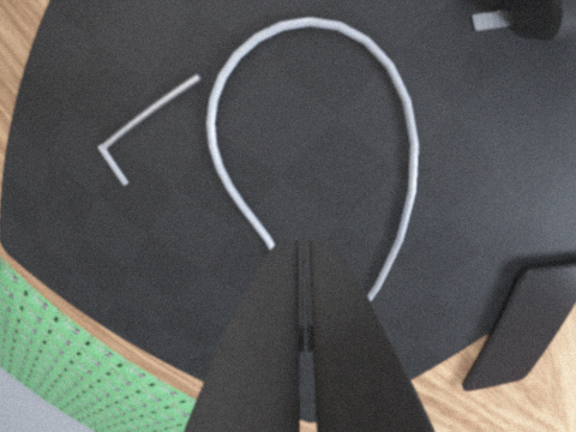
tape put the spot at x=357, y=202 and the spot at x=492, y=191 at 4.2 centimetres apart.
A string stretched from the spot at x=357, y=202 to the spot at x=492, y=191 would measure 4.2 centimetres.
